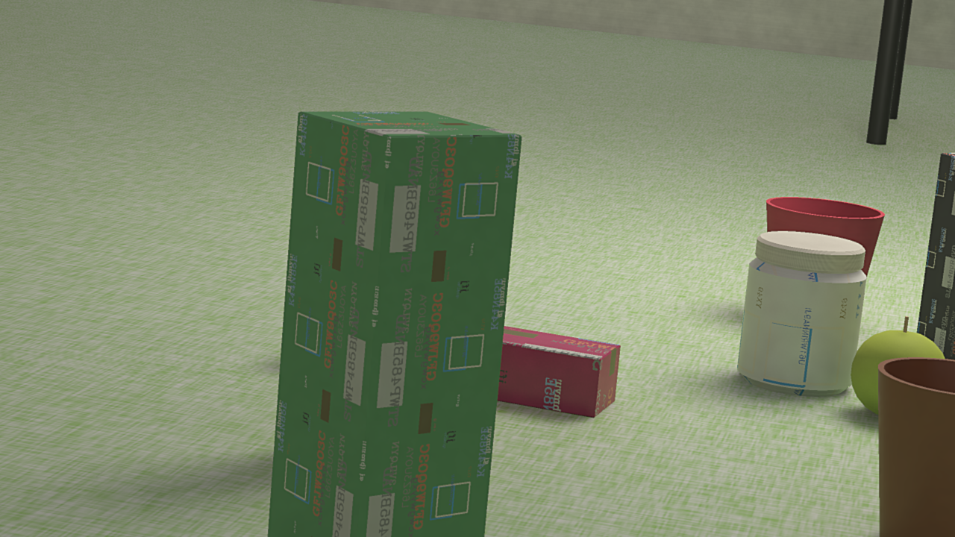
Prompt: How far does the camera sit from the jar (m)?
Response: approx. 1.31 meters

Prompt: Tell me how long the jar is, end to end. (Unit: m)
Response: approx. 0.11 meters

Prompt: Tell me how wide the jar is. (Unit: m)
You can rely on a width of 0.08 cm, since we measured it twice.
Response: Roughly 0.08 meters. The 0.08 cm figure must have the wrong number or unit.

